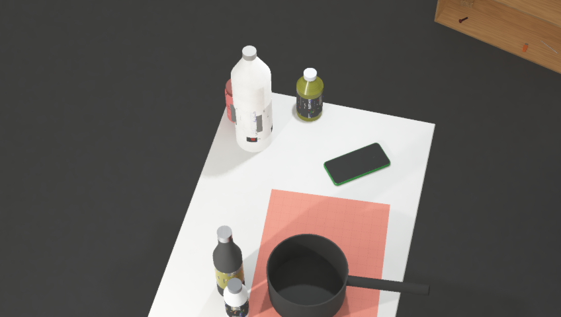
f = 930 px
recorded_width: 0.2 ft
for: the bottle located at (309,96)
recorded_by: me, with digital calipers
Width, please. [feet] 0.2 ft
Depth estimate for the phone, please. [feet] approx. 7.1 ft
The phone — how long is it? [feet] approx. 0.5 ft
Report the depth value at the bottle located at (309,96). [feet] approx. 7.1 ft
